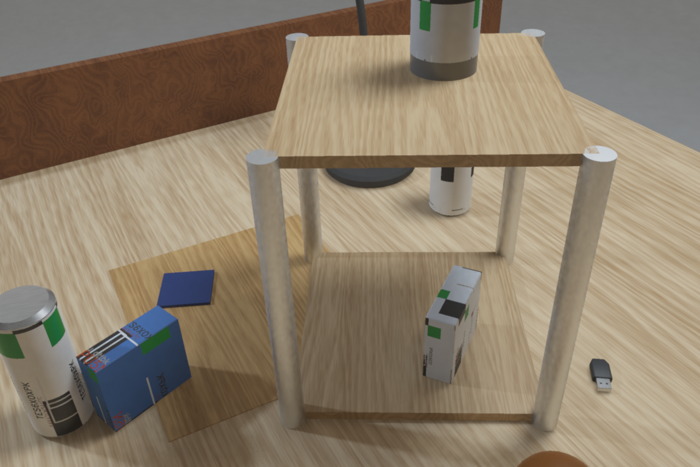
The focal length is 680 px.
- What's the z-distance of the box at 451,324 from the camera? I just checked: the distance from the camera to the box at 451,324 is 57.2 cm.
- 57.2 cm
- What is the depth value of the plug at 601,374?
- about 62 cm
